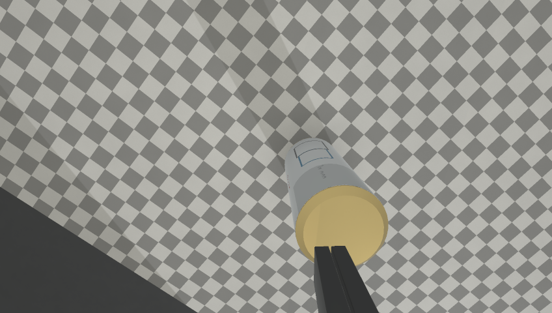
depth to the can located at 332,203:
6.2 inches
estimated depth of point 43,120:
10.8 inches
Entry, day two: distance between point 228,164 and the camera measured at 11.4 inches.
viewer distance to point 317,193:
6.3 inches
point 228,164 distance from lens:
11.4 inches
